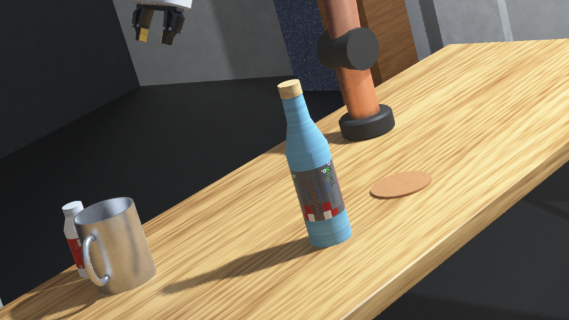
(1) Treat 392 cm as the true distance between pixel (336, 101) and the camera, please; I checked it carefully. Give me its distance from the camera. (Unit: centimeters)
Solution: 392 cm
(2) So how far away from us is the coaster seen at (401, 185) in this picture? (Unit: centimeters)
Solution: 134 cm
